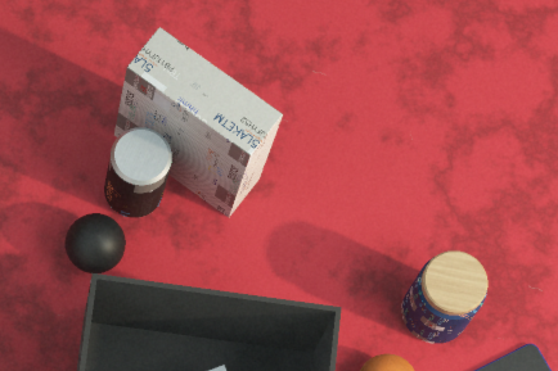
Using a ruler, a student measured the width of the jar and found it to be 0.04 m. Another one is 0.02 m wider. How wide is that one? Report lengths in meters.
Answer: 0.06 m.
